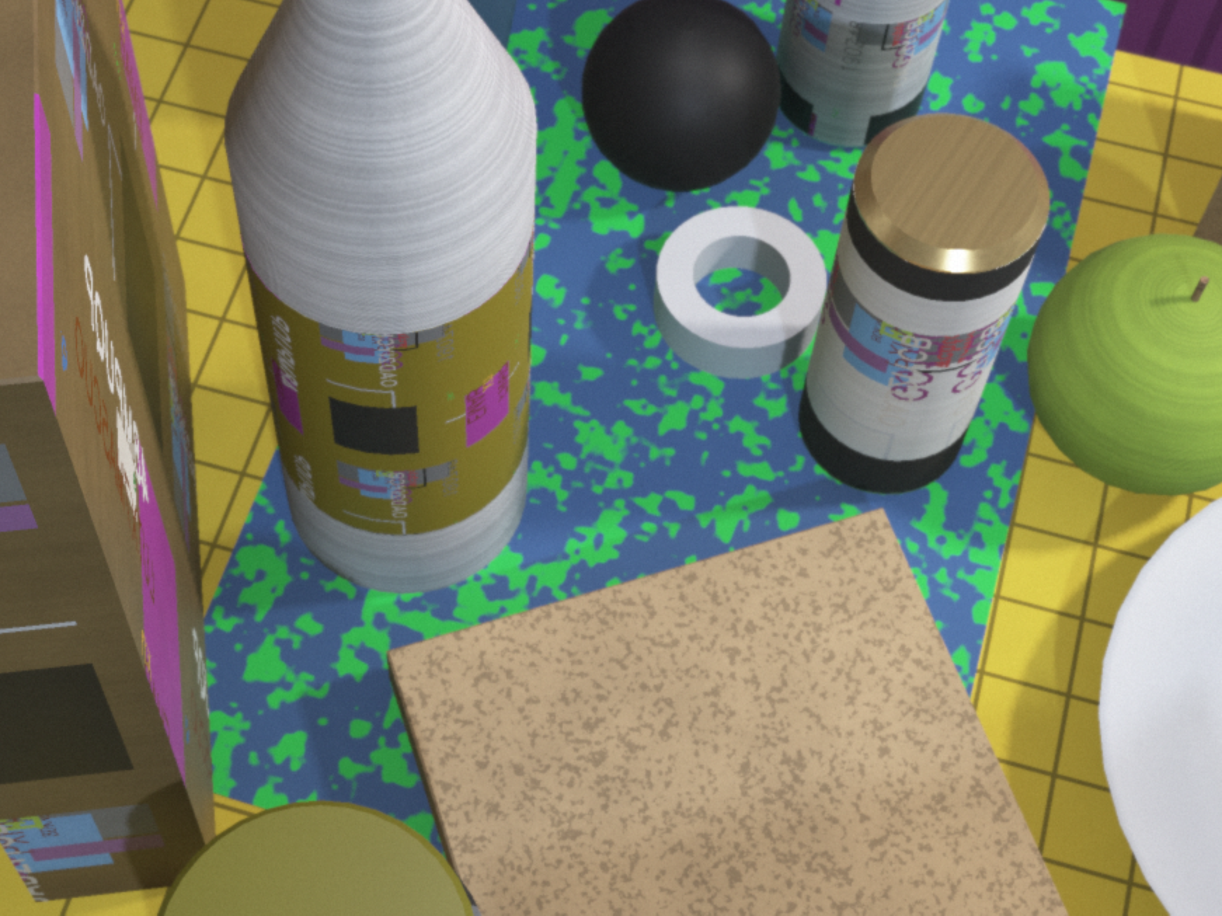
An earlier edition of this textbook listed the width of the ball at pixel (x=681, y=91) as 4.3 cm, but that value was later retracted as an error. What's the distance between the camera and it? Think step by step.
True size ≈ 6.5 cm
Edge pixels: (610, 162), (752, 20)
Apparent size = √((752 − 610)² + (162 − 20)²) = 201 px
Focal length ≈ 2180 px
Depth = focal length × true size ÷ apparent size = 2180 × 6.5 ÷ 201 = 70.5 cm
